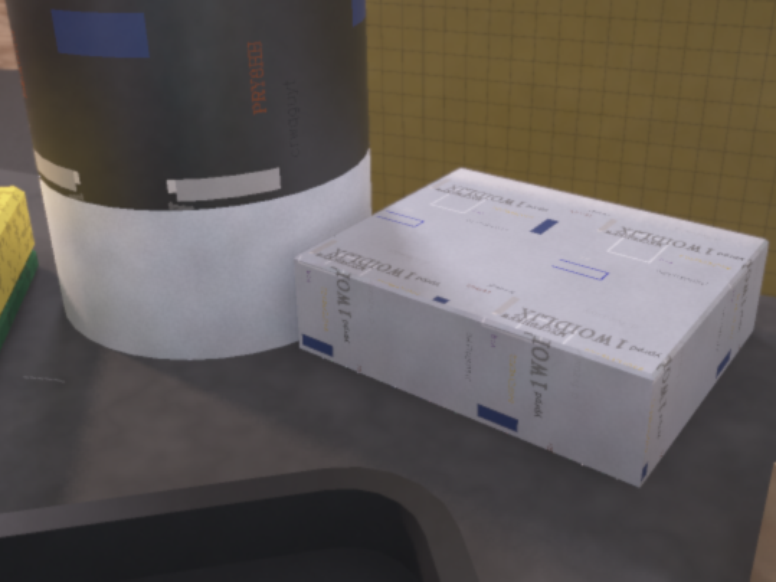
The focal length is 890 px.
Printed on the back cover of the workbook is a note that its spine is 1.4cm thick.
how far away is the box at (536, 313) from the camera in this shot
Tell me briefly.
About 18.6cm from the camera.
